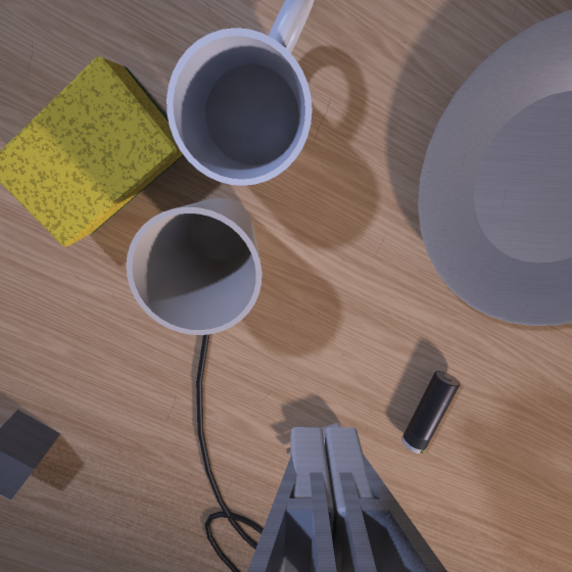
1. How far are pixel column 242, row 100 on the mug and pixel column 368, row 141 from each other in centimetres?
8.8 centimetres
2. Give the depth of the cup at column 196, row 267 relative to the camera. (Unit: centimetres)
28.5 centimetres
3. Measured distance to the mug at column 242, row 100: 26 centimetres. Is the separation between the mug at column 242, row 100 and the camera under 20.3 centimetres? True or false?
false
